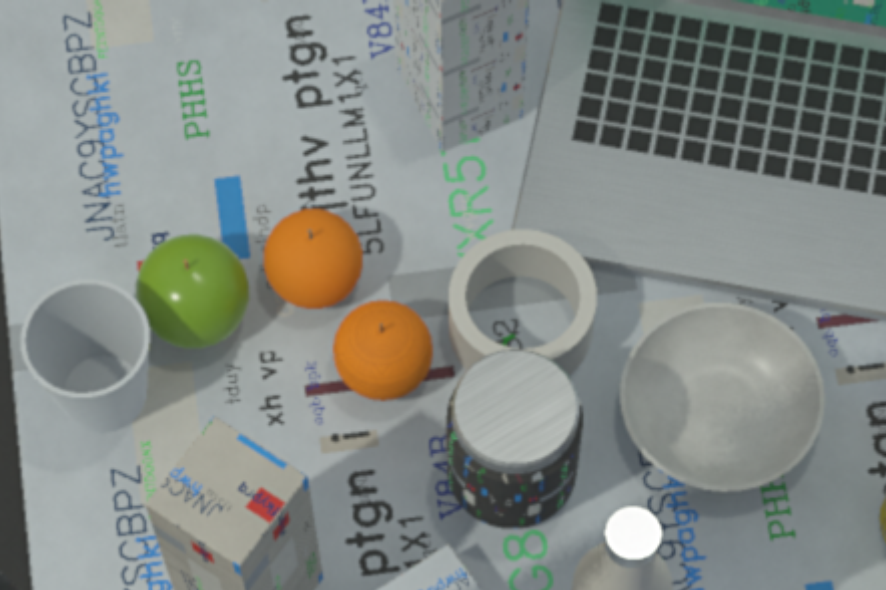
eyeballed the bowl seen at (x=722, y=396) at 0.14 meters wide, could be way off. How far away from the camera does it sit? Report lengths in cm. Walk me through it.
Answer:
True span ≈ 13.2 cm
Edge pixels: (653, 328), (792, 467)
Span in the image = √((792 - 653)² + (467 - 328)²) = 197 px
Focal length ≈ 2470 px
Depth = focal length · true span / span in the image = 2470 · 13.2 / 197 = 165.5 cm
